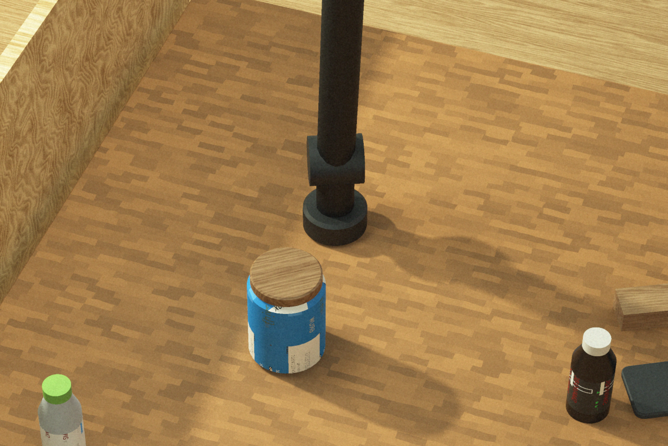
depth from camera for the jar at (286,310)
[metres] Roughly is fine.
Roughly 2.3 m

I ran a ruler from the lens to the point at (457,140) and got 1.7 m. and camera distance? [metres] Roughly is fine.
1.7 m

